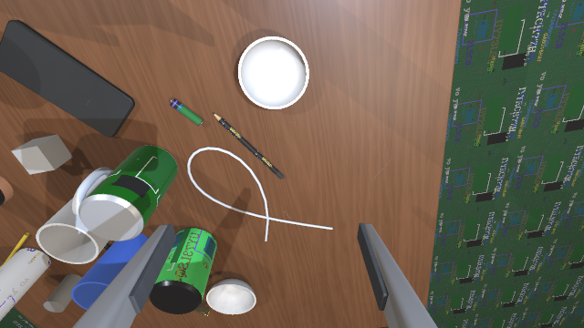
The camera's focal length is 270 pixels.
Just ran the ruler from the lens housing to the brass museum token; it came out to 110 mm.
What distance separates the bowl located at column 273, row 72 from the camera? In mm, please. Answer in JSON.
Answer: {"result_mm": 335}
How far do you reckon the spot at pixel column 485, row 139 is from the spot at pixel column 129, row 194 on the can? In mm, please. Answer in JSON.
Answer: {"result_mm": 1612}
